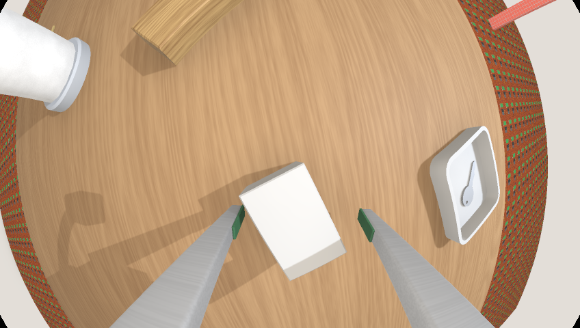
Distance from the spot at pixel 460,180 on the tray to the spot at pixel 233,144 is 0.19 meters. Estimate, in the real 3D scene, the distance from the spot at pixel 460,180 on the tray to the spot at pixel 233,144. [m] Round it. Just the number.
0.19
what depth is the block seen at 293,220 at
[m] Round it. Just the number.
0.09
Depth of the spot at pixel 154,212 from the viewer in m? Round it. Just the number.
0.12
